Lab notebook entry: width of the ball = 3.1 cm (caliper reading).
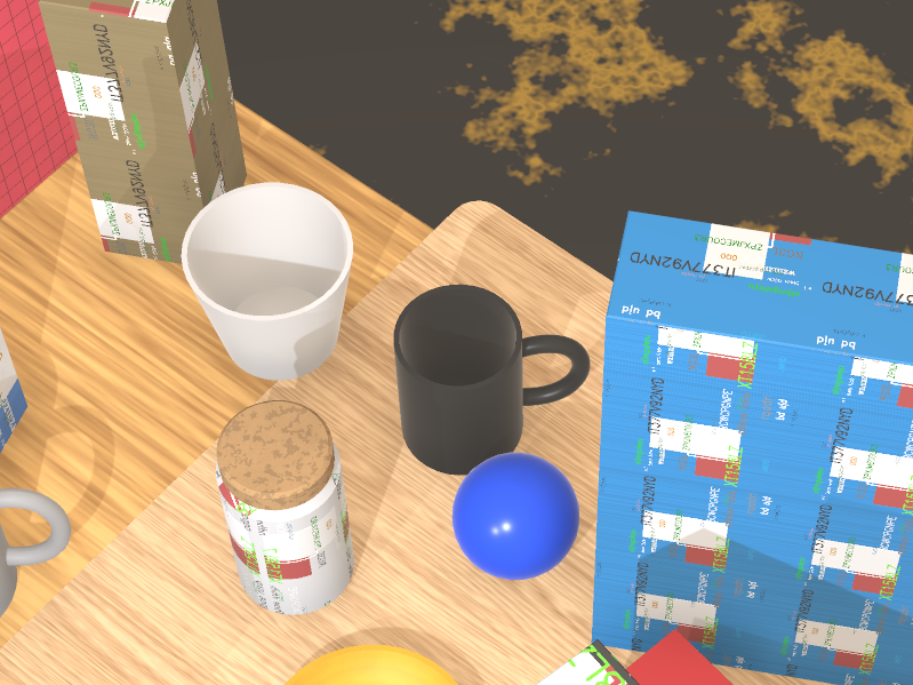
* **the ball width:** 3.1 cm
